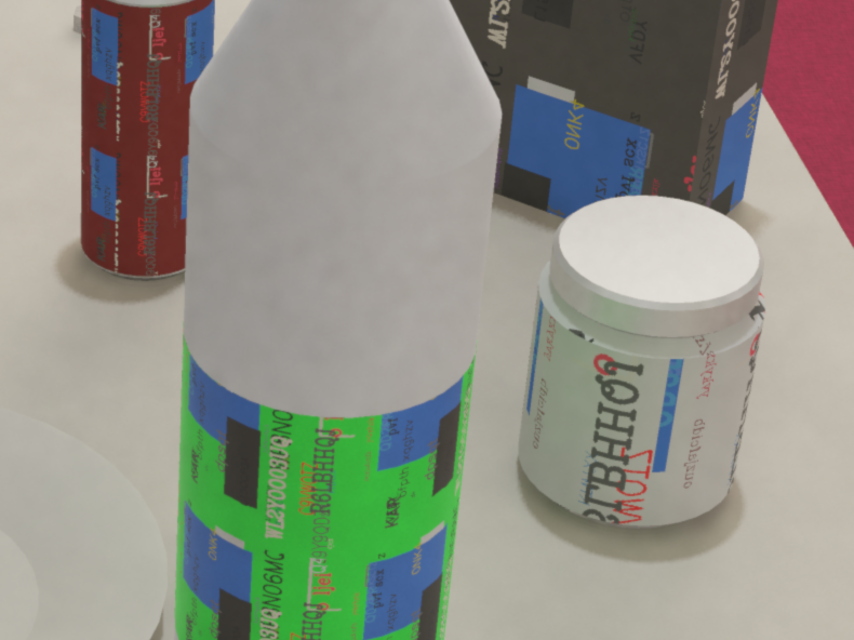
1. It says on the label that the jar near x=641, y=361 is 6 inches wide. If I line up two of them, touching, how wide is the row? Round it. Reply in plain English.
It works out to 12 inches.
